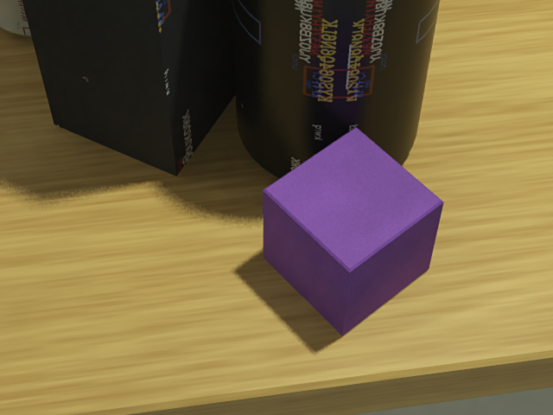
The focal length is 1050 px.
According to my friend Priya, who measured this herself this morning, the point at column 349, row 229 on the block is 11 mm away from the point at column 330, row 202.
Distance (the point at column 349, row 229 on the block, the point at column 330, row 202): 11 mm
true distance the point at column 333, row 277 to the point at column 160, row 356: 61 mm
